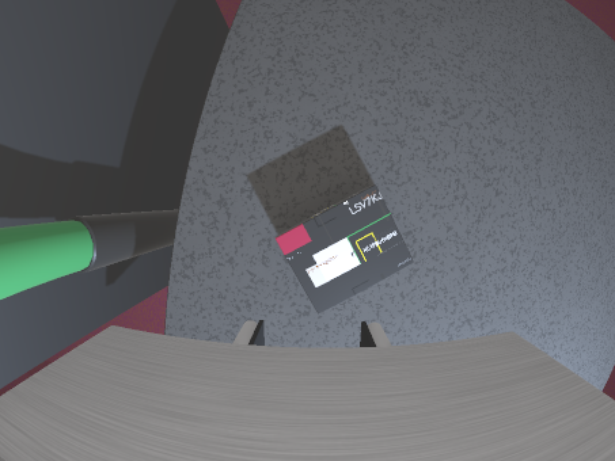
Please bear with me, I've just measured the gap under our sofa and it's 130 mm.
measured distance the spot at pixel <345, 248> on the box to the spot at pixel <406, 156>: 152 mm
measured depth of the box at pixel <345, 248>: 326 mm
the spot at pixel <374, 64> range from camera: 353 mm
